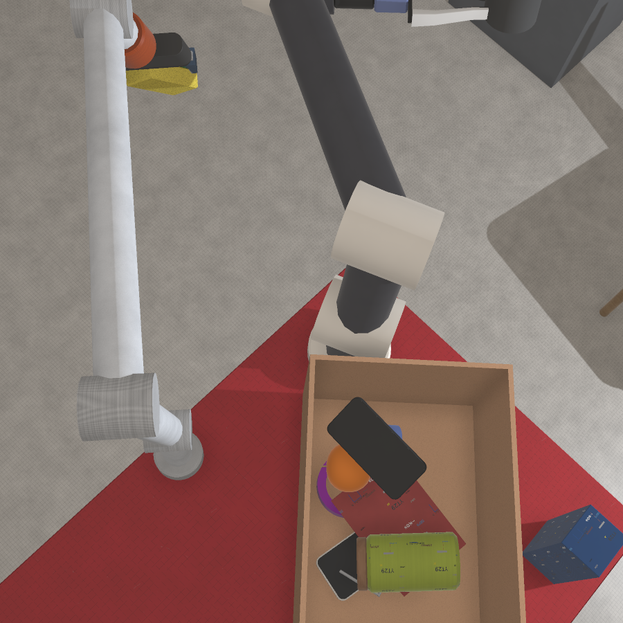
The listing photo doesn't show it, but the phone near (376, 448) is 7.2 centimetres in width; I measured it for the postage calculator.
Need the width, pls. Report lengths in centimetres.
7.2 centimetres
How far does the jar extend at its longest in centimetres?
14.9 centimetres
